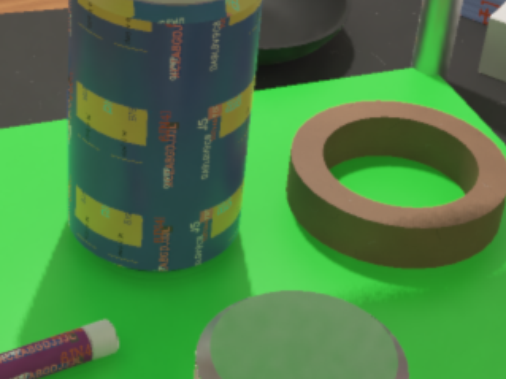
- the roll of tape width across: 10.2 cm
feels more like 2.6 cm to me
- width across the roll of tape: 10.2 cm
